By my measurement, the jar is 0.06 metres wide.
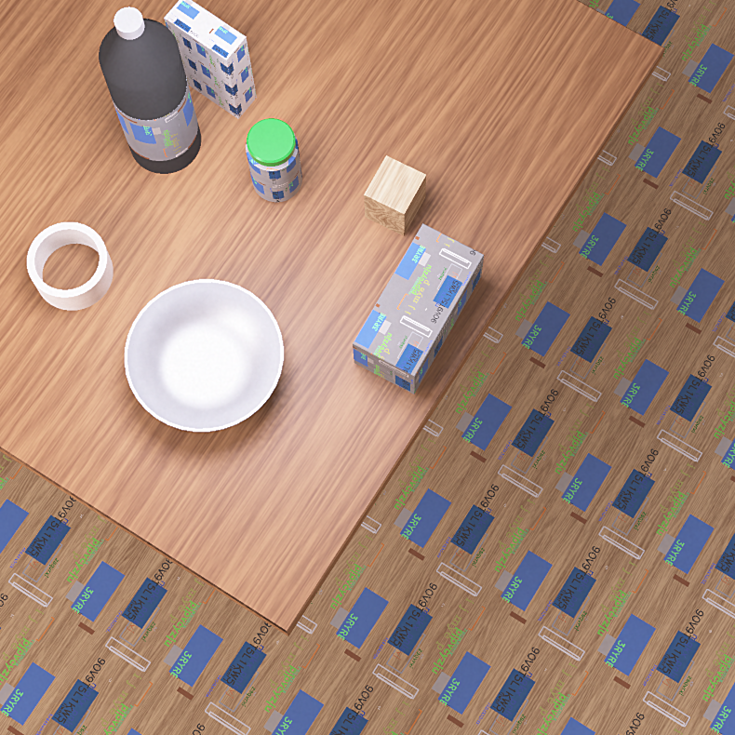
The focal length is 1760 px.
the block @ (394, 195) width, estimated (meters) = 0.07
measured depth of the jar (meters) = 2.04
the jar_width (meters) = 0.06
